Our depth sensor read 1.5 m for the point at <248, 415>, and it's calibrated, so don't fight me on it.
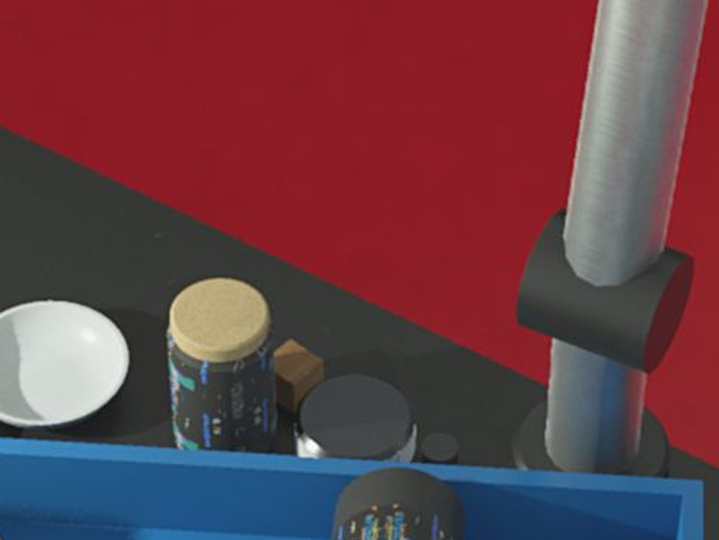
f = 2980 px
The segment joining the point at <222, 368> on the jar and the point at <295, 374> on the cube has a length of 0.08 m.
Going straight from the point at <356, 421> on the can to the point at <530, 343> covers 0.99 m.
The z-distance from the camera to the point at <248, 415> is 1.5 m.
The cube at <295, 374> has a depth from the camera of 1.54 m.
